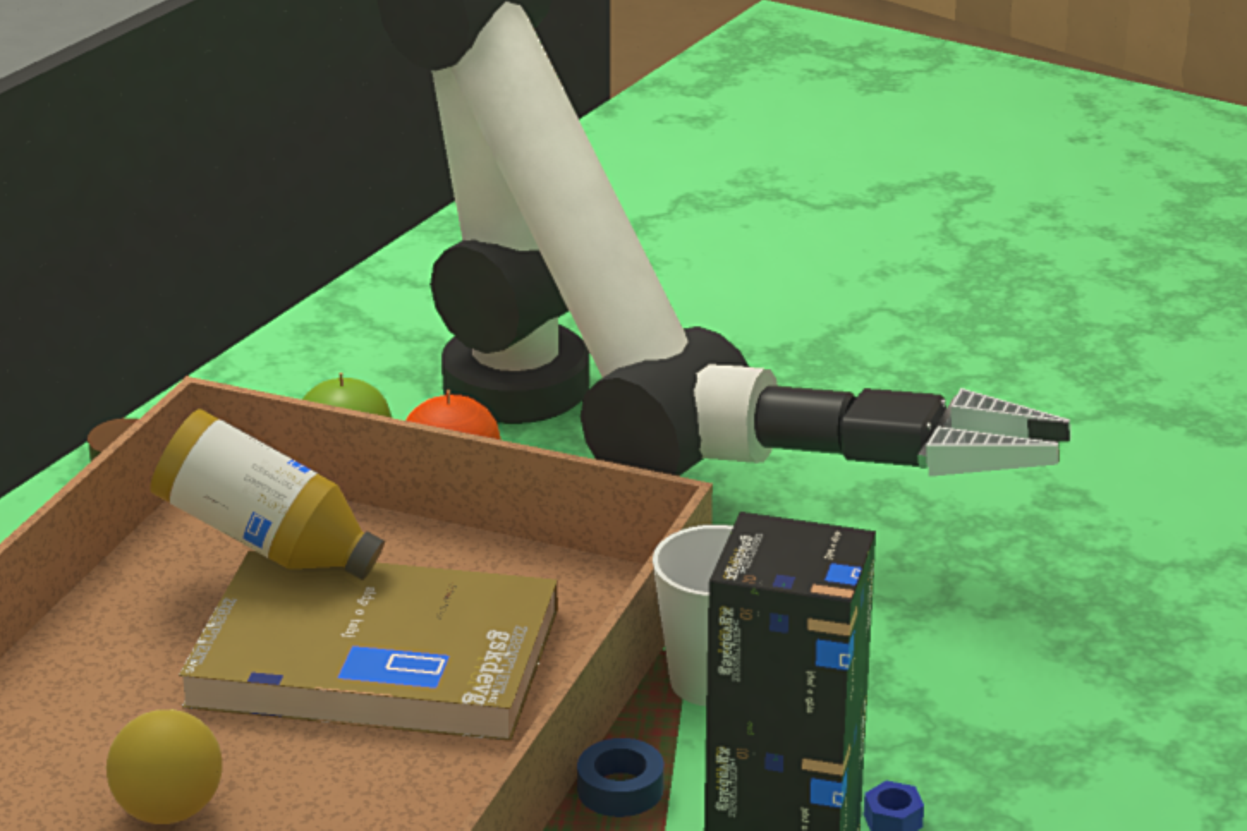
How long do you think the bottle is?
0.15 m

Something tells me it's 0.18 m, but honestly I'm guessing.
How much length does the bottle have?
0.15 m

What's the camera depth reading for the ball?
1.53 m

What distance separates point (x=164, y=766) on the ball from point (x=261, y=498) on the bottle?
0.24 m

